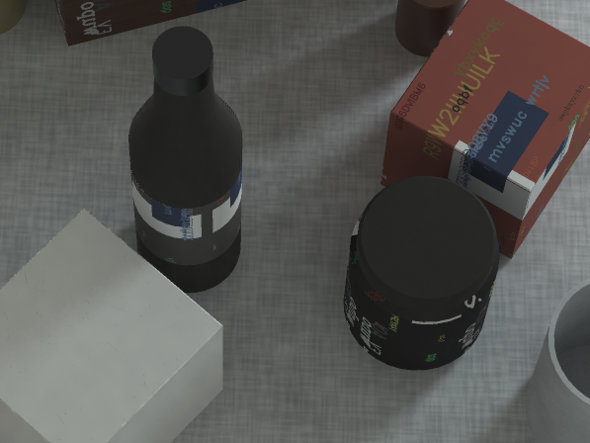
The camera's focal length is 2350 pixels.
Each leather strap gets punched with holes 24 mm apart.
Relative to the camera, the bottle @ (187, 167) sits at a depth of 1213 mm.
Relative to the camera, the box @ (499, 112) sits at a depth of 1299 mm.
